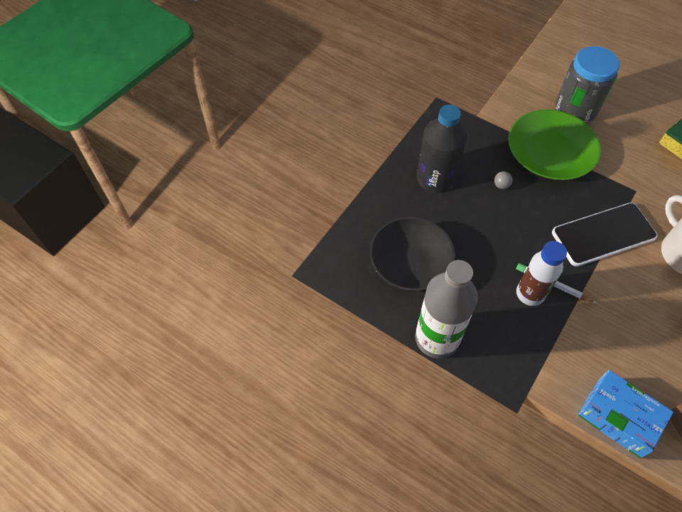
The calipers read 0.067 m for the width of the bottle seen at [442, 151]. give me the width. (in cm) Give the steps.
Actual size ~ 6.7 cm (given)
There's nothing to calculate: the width is 6.7 cm.
